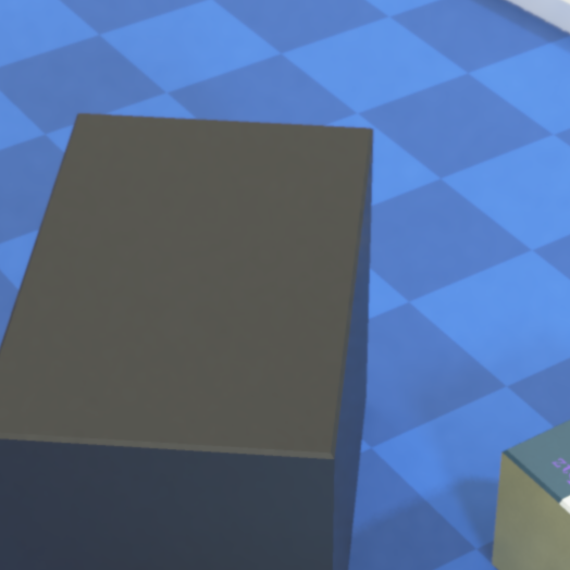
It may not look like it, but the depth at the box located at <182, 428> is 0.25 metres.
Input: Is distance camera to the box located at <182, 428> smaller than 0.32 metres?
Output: Yes.
